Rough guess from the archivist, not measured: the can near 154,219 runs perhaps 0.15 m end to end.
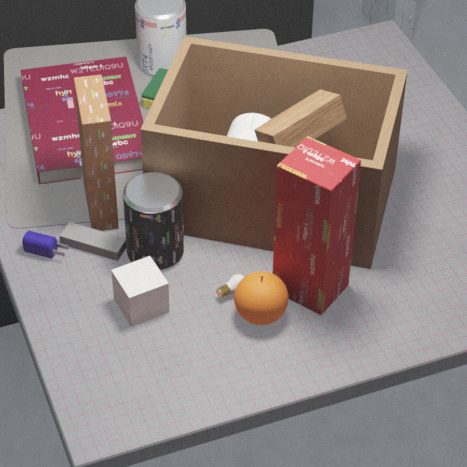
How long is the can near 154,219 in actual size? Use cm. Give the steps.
Distance ≈ 166.7 cm
Edges: (152, 172), (154, 262)
Apparent span = √((154 - 152)² + (262 - 172)²) = 90 px
Focal length ≈ 1320 px
Physical span = distance · apparent span / focal length = 166.7 · 90 / 1320 = 11.4 cm
